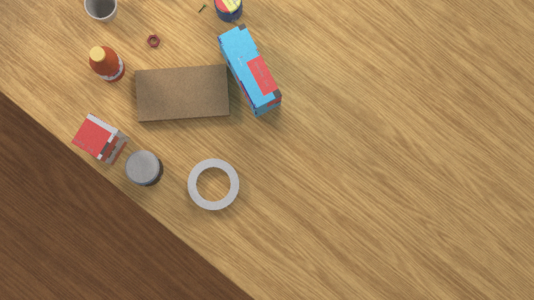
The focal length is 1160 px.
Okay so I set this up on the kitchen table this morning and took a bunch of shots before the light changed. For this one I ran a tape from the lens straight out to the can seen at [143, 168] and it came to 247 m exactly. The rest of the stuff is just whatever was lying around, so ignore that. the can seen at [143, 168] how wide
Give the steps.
247 m can't be right, so I'll go by the picture.
Depth: about 247.1 cm
Edge pixels: (127, 160), (161, 177)
Apparent size = sqrt((161 - 127)^2 + (177 - 160)^2) = 38 px
Physical size = depth * apparent size / focal length = 247.1 * 38 / 1160 = 8.1 cm
